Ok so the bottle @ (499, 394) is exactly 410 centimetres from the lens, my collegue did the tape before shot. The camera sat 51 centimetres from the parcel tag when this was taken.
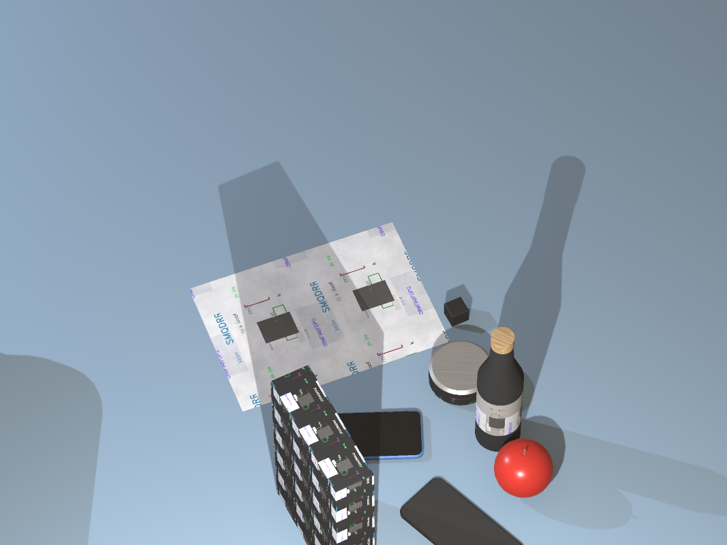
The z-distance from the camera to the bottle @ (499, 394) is 410 centimetres.
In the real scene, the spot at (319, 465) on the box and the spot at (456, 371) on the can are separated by 41 centimetres, point to point.
